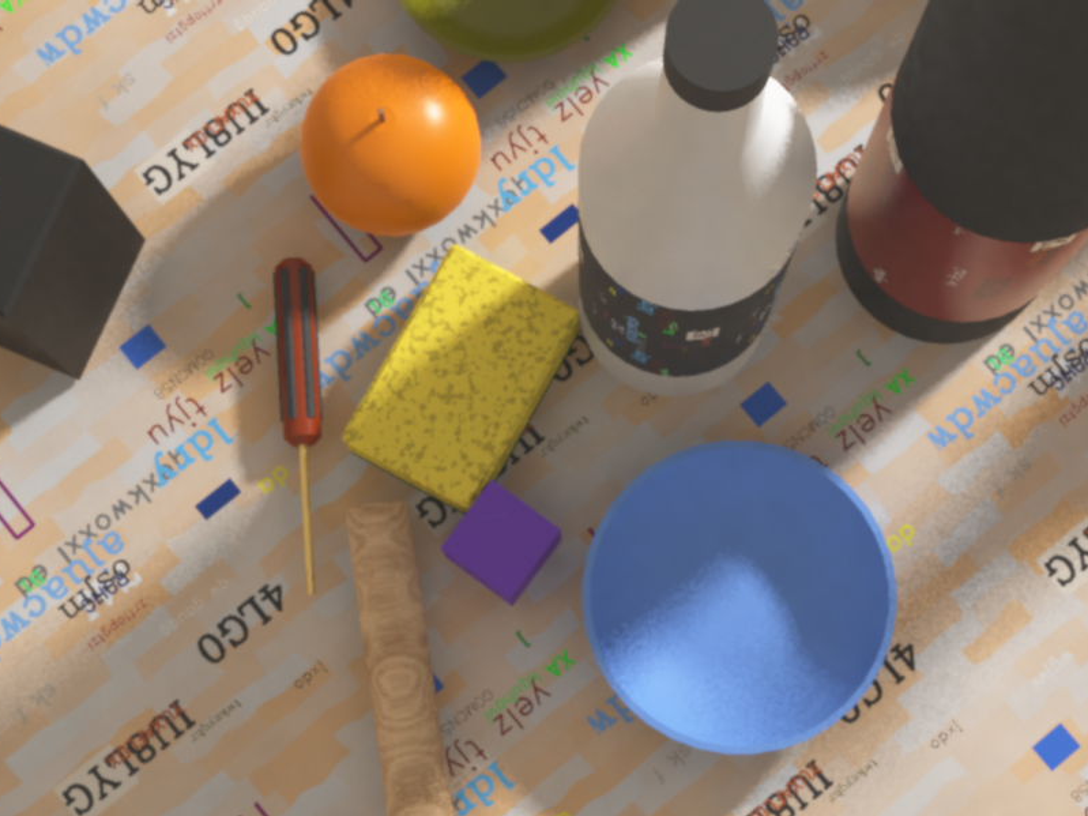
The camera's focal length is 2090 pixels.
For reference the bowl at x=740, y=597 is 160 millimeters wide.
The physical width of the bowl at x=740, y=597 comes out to 160 millimeters.
